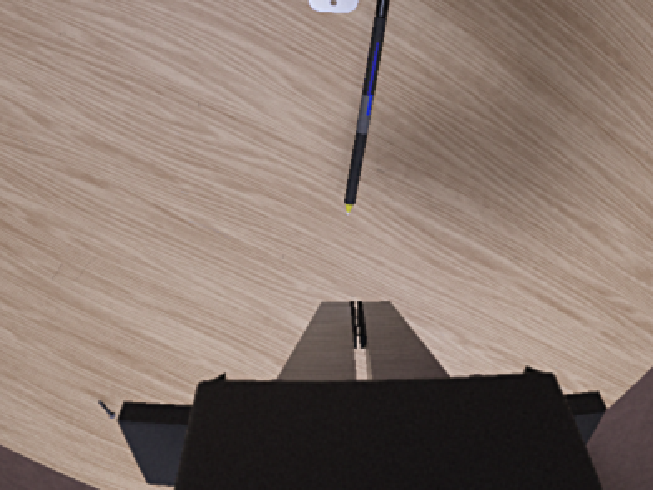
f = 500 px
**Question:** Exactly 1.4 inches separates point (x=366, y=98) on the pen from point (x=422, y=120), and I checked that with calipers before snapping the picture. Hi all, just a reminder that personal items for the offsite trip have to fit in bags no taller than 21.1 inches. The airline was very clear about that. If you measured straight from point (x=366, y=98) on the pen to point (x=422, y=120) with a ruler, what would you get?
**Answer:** 1.4 inches

